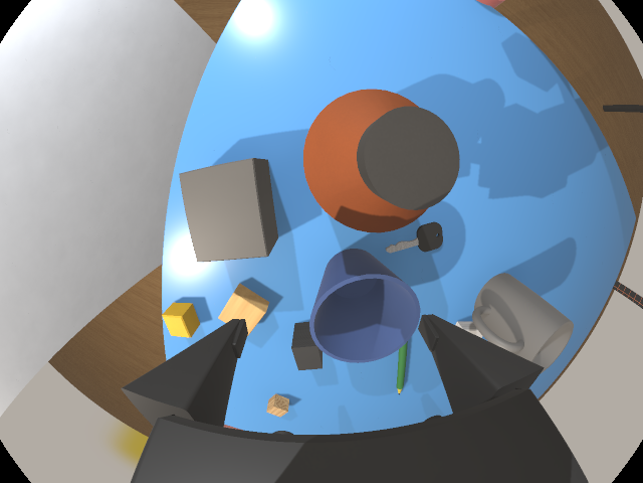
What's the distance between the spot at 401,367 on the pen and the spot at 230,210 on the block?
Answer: approx 26 cm
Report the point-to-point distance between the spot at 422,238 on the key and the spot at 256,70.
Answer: Around 22 cm.
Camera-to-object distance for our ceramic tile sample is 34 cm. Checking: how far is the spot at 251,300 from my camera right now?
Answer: I'd say 22 cm.
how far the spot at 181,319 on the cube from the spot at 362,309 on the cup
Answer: 19 cm
